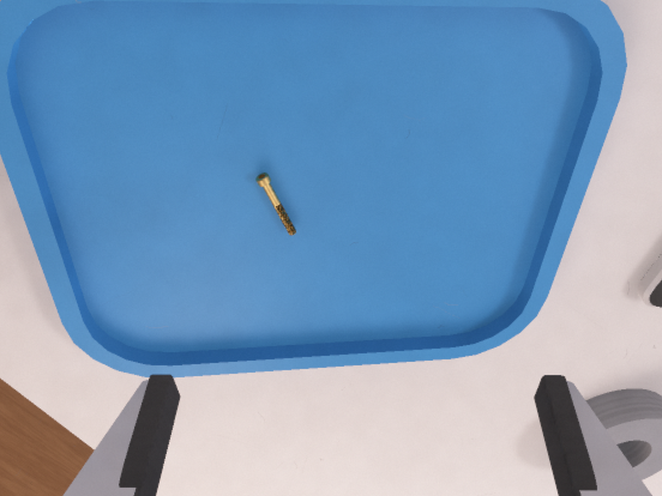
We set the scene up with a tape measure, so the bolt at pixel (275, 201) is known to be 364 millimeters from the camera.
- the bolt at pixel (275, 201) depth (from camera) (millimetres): 364
